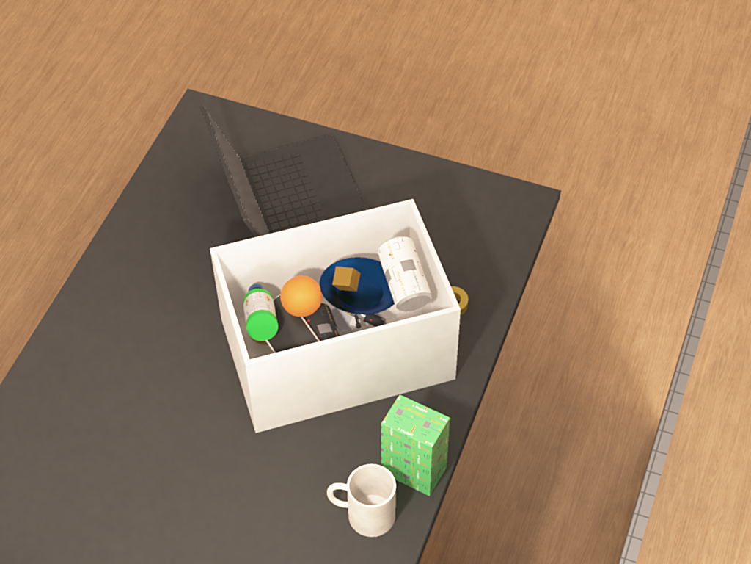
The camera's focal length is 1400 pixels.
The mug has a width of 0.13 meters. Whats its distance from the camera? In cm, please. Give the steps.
Real size ≈ 13.0 cm (your figure)
Edge pixels: (349, 516), (394, 478)
Size in the image = √((394 − 349)² + (516 − 478)²) = 59 px
Depth = focal length × real size ÷ size in the image = 1400 × 13.0 ÷ 59 = 308.5 cm
